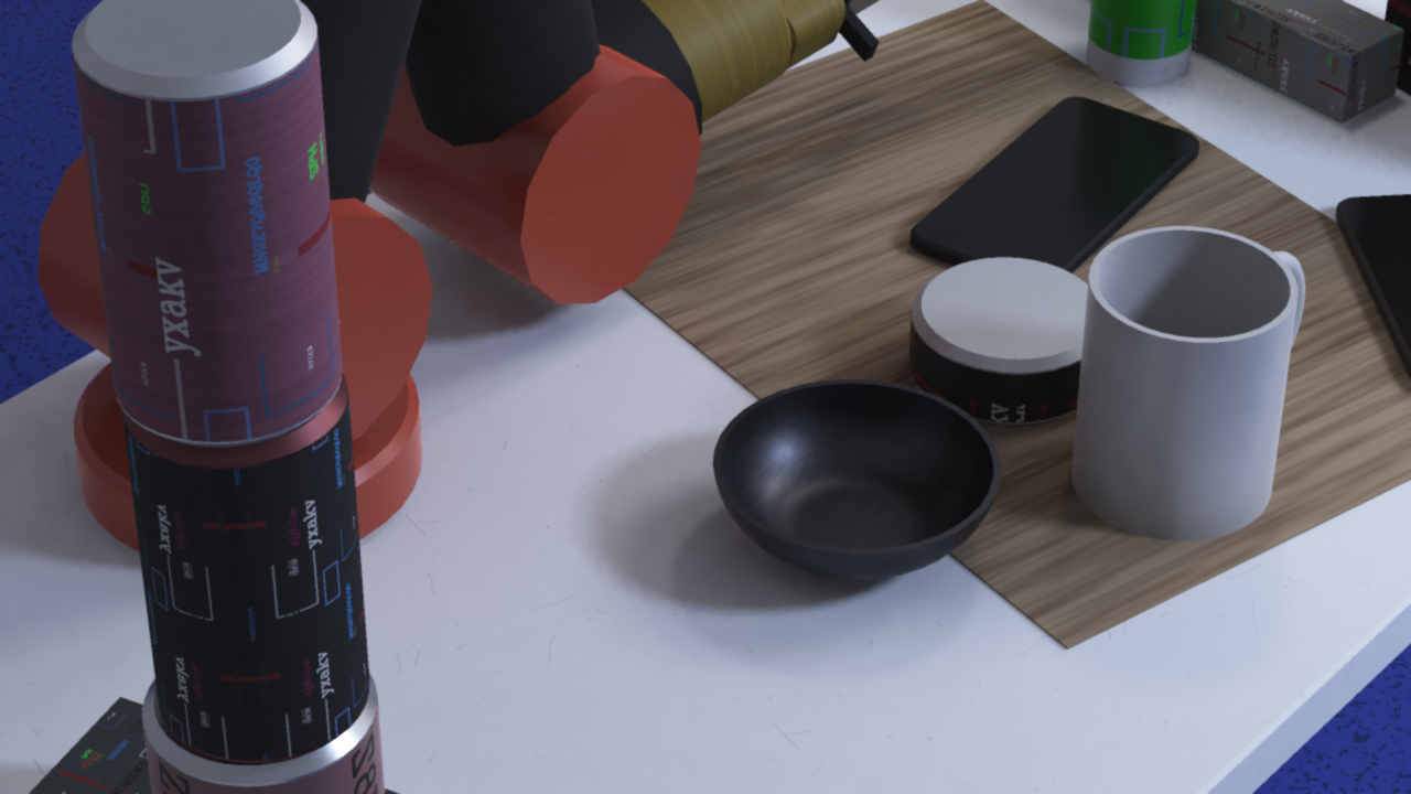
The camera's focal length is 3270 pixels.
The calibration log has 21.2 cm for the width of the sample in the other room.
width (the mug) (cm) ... 8.1
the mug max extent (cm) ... 12.8
